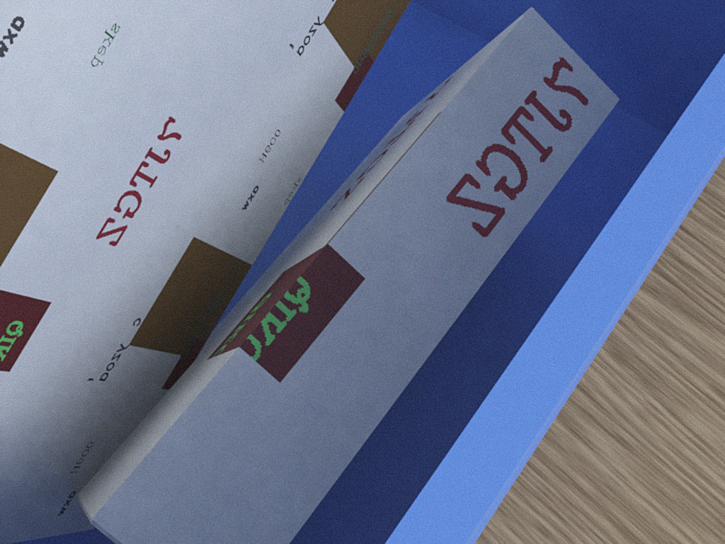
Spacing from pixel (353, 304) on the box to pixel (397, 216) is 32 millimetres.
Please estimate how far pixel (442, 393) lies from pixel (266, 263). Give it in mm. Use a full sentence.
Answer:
From pixel (442, 393) to pixel (266, 263) it is 100 millimetres.
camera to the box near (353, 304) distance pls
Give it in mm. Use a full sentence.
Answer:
Along the camera's viewing axis, the box near (353, 304) is 248 millimetres out.
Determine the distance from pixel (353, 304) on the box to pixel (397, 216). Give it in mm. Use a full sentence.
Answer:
From pixel (353, 304) on the box to pixel (397, 216) it is 32 millimetres.
